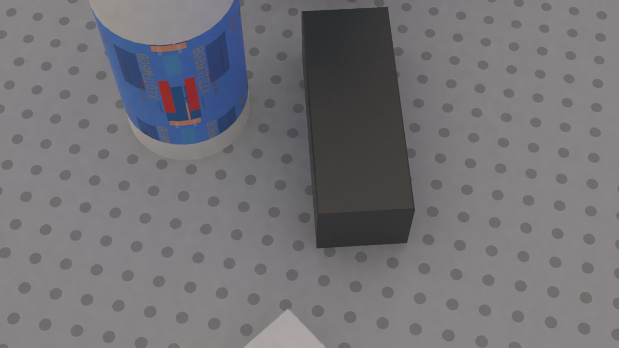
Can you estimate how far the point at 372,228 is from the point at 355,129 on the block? 4.4 cm.
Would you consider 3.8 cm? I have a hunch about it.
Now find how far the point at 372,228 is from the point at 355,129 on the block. 4.4 cm.
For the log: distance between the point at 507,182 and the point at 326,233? 9.3 cm.
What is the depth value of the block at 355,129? 39.8 cm.
